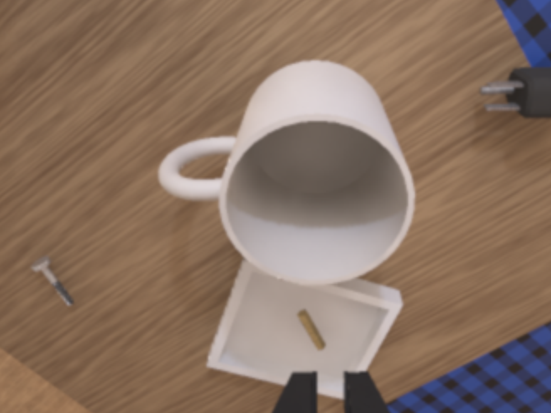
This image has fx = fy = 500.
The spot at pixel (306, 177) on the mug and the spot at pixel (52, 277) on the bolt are 0.189 m apart.
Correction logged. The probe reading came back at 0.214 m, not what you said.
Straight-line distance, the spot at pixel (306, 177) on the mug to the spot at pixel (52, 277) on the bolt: 0.214 m.
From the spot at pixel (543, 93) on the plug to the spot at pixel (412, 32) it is 0.088 m.
